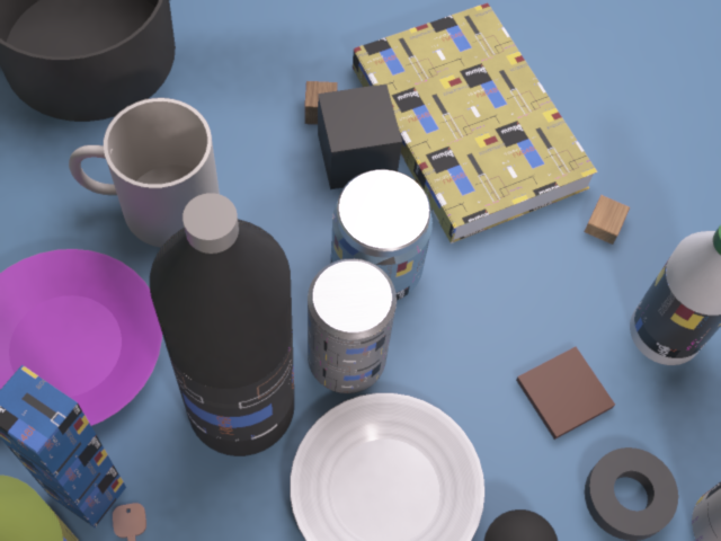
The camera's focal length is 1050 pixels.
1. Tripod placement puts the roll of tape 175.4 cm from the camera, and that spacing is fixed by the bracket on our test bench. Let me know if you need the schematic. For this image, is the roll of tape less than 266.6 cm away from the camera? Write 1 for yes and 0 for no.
1
